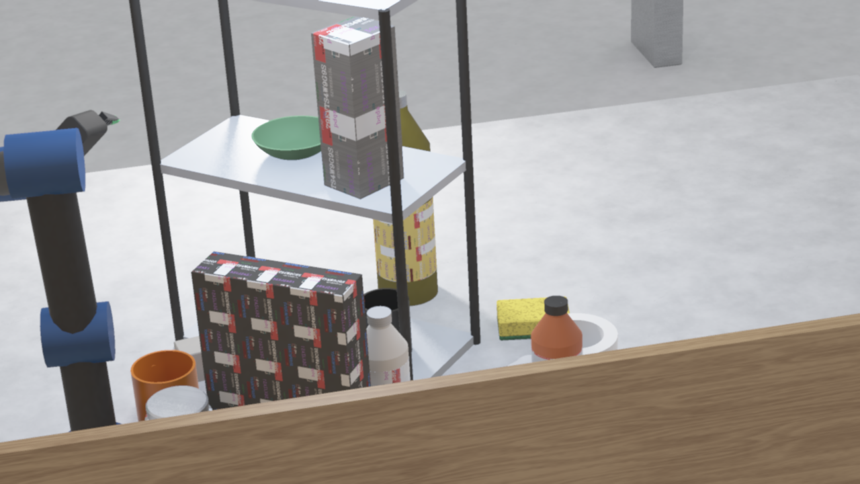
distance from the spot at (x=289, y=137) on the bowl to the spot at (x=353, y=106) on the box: 0.8ft.
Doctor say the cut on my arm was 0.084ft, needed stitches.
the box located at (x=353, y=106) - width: 0.3ft.
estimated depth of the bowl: 7.6ft.
